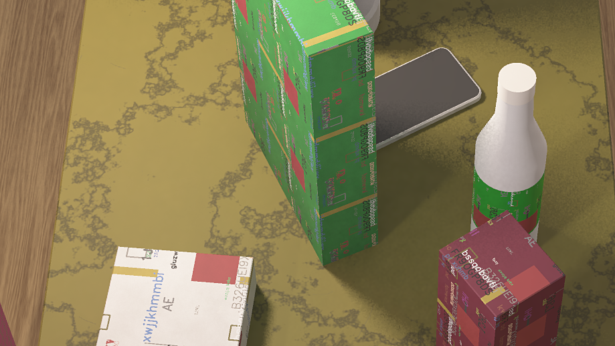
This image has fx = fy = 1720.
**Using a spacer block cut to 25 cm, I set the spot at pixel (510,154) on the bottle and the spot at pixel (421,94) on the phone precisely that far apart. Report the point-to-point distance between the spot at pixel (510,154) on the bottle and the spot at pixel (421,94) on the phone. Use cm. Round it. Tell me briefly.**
No need to estimate: it's 25 cm.

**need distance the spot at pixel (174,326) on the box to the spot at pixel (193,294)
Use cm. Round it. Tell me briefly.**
4 cm

